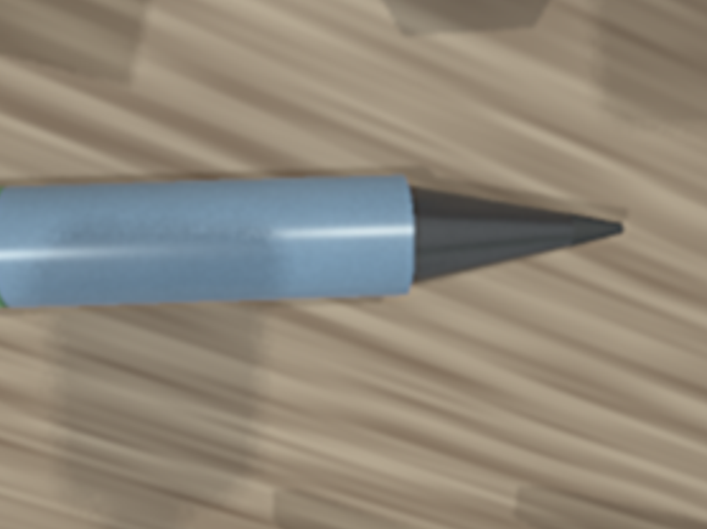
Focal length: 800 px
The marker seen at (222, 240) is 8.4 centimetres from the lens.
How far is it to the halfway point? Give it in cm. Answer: 4.2
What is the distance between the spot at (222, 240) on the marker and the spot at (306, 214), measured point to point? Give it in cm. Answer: 0.9
